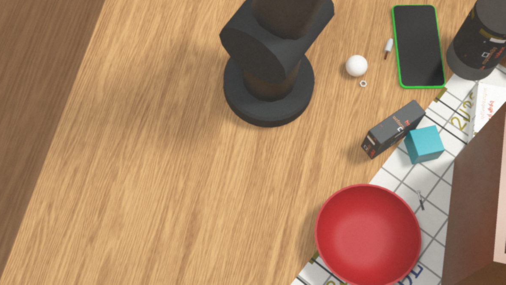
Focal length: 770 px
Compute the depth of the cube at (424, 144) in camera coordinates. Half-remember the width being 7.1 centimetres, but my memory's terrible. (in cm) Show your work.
True size ≈ 4.9 cm
Edges: (407, 150), (440, 138)
Size in pixels = √((440 - 407)² + (150 - 138)²) = 35 px
Depth = focal length × true size / size in pixels = 770 × 4.9 / 35 = 107.8 cm
